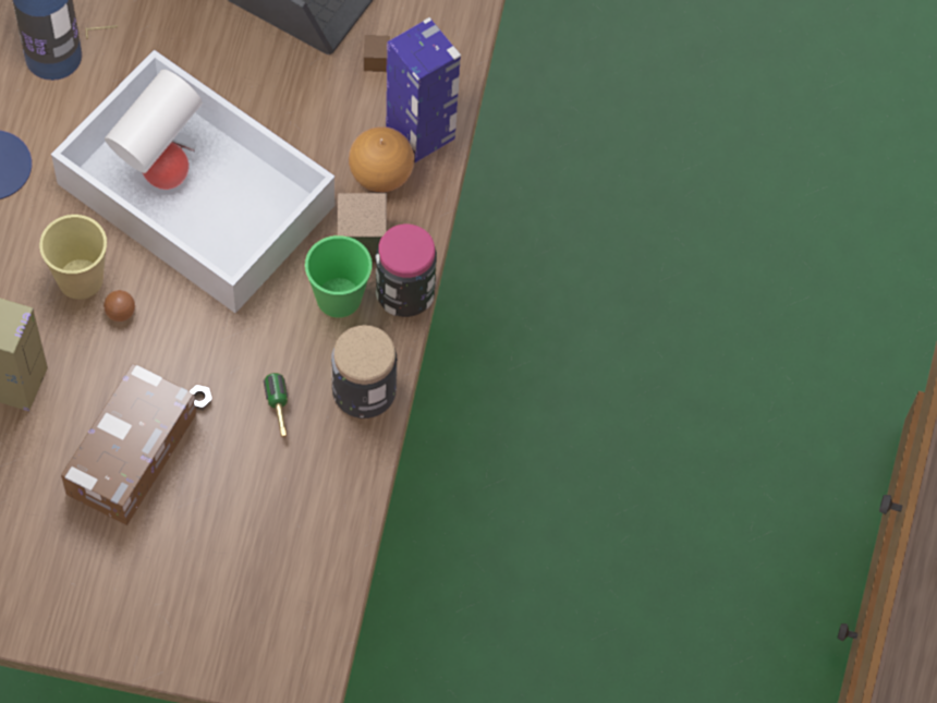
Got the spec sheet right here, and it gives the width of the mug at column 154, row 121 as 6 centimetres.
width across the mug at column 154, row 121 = 6 centimetres
